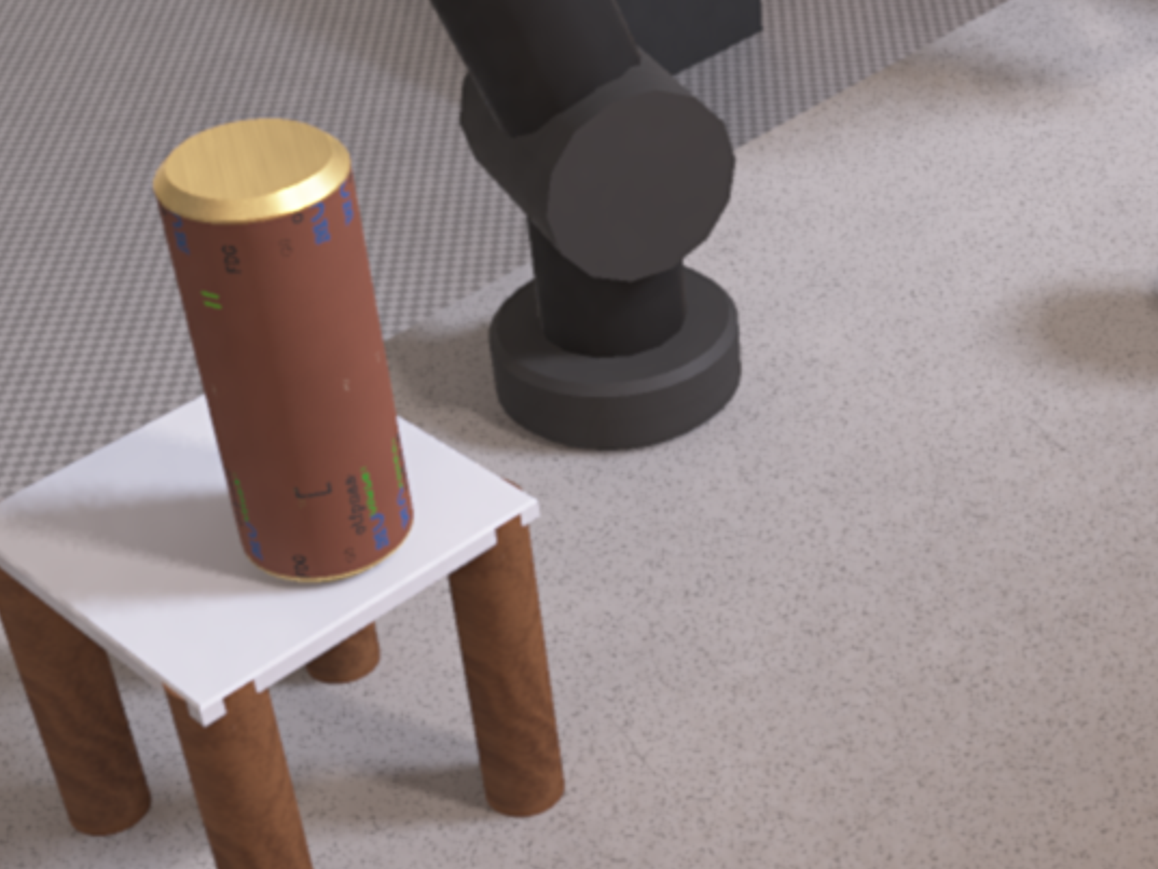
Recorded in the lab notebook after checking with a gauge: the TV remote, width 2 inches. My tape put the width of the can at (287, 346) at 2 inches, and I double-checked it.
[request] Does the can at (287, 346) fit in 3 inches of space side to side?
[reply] Yes
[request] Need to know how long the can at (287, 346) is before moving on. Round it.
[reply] Around 5 inches
